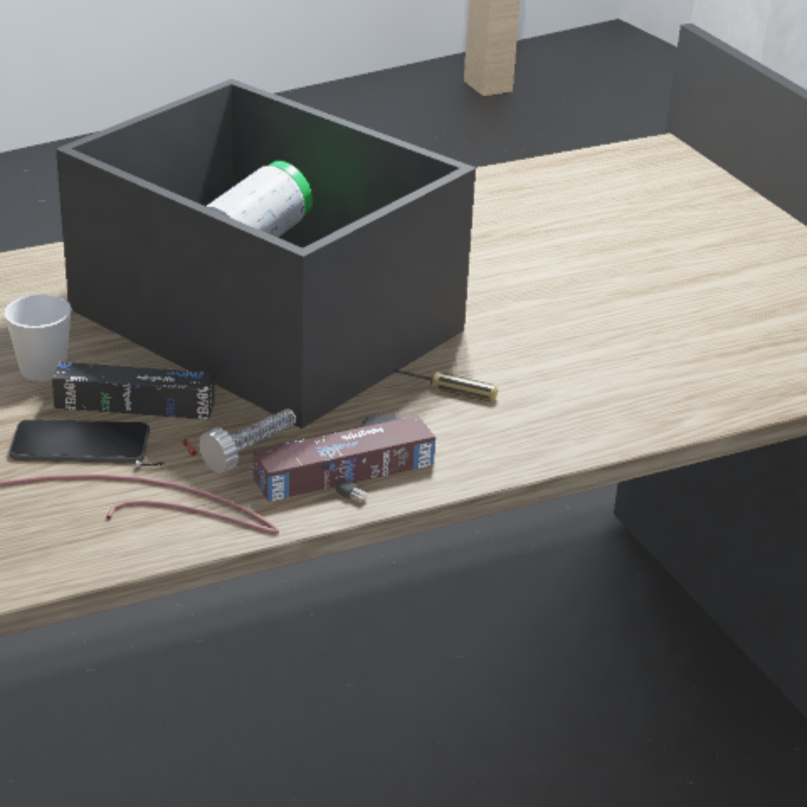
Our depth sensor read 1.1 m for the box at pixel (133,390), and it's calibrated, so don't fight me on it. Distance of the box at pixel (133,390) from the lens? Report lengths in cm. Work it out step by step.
Depth ≈ 110.0 cm (as stated)
So the depth is 110.0 cm.
